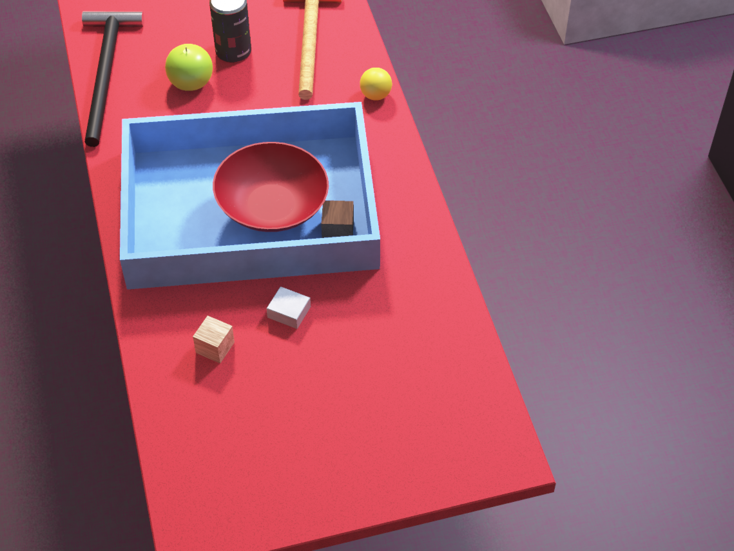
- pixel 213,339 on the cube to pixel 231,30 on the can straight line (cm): 64
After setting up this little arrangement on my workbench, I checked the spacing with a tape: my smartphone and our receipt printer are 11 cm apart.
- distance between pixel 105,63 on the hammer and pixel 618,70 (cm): 158
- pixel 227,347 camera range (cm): 199
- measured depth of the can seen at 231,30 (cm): 231
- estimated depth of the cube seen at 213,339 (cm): 196
